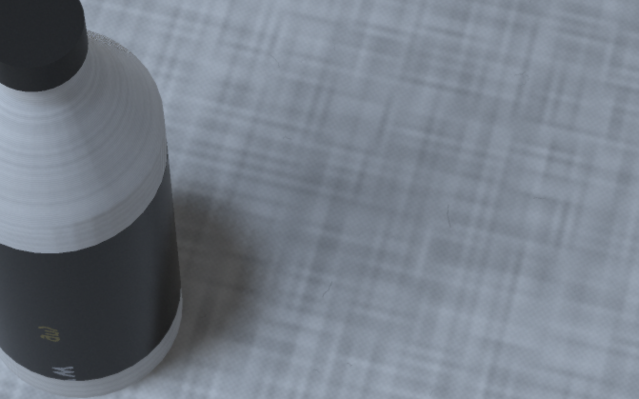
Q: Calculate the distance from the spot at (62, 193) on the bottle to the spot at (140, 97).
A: 1.5 inches or so.
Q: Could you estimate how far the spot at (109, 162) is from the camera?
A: 25.4 inches.
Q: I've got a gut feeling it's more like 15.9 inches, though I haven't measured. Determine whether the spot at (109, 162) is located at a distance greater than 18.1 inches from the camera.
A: yes
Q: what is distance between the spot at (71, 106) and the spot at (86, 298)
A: Roughly 3.4 inches.
